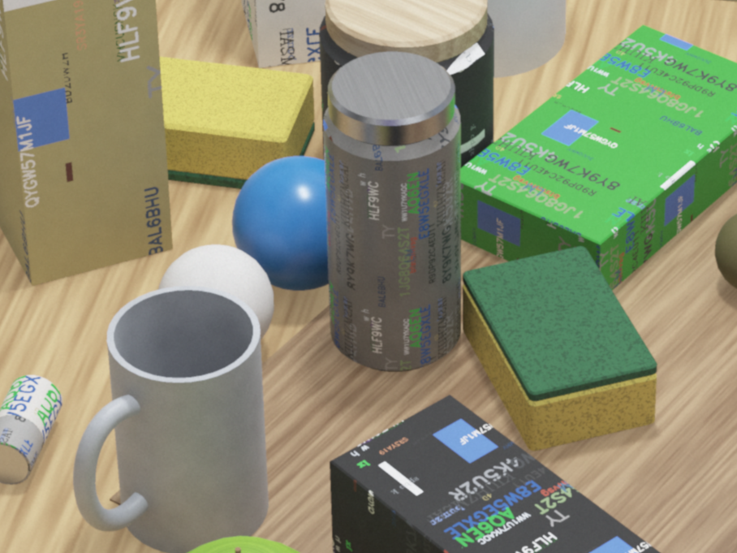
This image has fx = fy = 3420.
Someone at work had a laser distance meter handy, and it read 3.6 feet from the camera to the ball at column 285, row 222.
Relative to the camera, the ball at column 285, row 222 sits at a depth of 3.6 feet.
